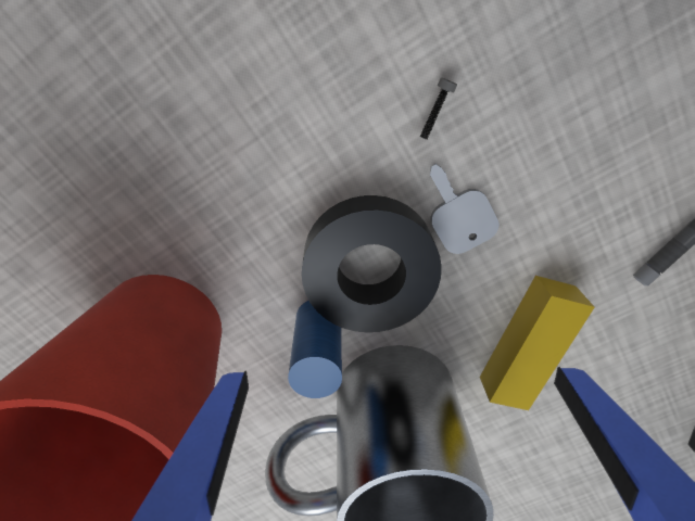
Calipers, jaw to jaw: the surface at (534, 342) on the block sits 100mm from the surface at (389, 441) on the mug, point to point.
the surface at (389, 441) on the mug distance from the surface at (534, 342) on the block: 100mm
